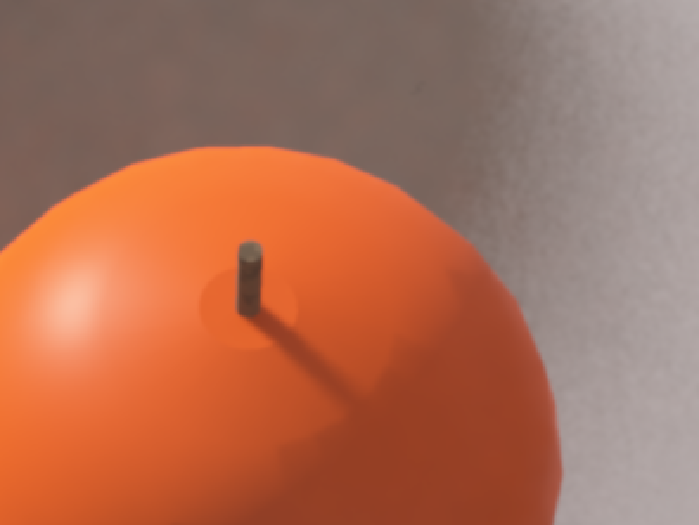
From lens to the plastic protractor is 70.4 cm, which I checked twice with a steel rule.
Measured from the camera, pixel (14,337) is 33.3 cm away.
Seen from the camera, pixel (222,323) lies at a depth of 32.6 cm.
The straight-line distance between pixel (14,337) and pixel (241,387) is 2.6 cm.
